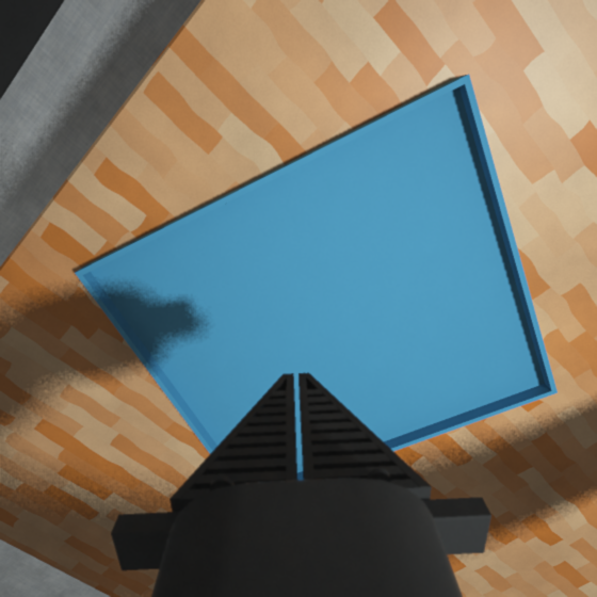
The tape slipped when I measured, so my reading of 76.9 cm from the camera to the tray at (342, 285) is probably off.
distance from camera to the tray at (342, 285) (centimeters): 27
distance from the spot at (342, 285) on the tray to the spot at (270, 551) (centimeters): 20.9
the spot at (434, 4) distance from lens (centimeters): 21.2
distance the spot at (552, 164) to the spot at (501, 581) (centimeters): 38.1
